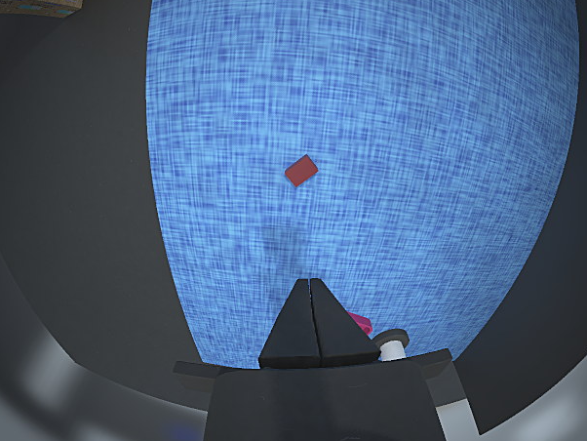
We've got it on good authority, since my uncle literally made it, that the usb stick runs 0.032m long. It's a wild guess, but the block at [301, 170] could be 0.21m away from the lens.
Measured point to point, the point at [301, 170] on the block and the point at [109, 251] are 1.933m apart.
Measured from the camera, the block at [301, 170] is 0.291m away.
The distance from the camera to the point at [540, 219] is 0.326m.
